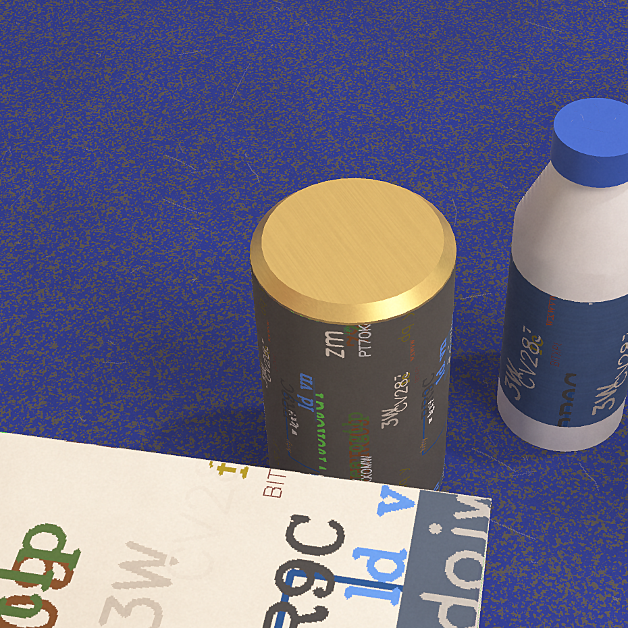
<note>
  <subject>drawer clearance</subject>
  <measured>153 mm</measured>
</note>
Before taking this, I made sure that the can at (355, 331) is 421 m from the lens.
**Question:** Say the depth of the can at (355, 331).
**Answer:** 421 m can't be right. It looks like about 421 mm.

